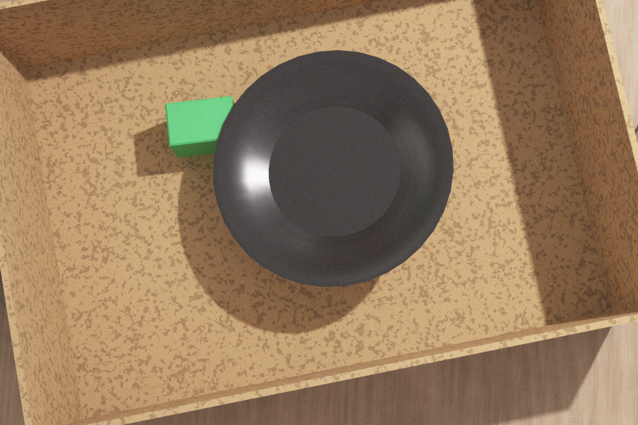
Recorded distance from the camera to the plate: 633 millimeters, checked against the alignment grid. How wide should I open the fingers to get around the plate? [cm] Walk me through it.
Distance = 63.3 cm (your figure)
Endpoints: (213, 168), (453, 168)
Apparent size = 453 - 213 = 240 px
Focal length ≈ 980 px
Actual size = distance × apparent size / focal length = 63.3 × 240 / 980 = 15.5 cm
